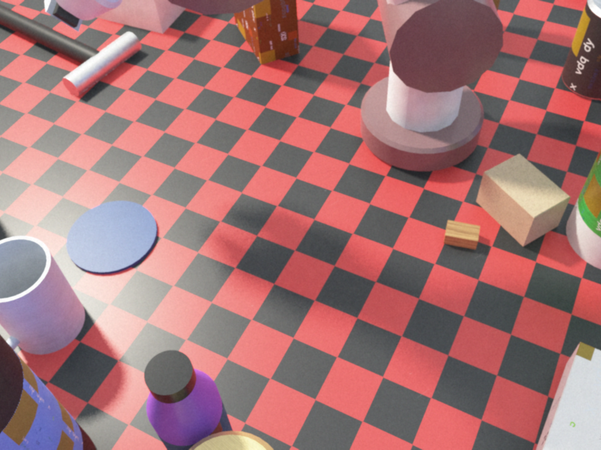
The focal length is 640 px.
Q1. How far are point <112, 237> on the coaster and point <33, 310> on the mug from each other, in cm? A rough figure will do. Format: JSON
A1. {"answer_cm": 14}

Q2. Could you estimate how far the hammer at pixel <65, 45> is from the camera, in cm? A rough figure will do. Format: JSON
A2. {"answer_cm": 83}

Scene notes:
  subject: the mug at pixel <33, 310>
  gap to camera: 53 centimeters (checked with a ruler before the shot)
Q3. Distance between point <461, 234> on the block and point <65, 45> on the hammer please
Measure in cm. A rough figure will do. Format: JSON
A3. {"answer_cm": 56}

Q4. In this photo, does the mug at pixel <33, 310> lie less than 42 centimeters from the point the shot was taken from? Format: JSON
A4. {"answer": false}

